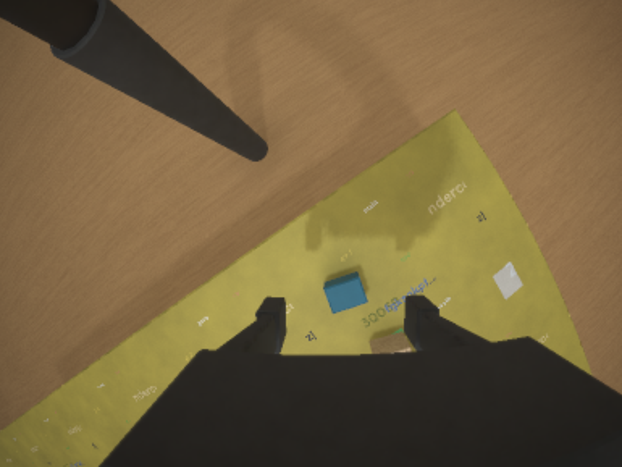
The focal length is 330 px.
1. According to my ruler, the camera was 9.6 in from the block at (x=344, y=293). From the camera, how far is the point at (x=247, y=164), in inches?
~45.4 in
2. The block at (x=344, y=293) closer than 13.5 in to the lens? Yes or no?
yes
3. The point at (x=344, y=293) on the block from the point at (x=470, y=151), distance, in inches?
~6.2 in
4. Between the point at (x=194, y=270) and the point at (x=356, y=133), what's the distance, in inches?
~30.9 in
